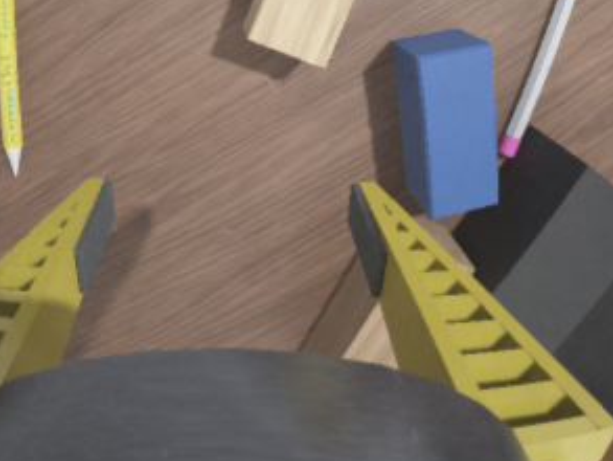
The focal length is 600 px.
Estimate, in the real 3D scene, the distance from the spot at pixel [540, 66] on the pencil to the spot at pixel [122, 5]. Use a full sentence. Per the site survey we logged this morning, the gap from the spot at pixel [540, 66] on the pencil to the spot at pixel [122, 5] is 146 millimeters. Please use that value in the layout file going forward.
A straight line from the spot at pixel [540, 66] on the pencil to the spot at pixel [122, 5] would be 146 millimeters long.
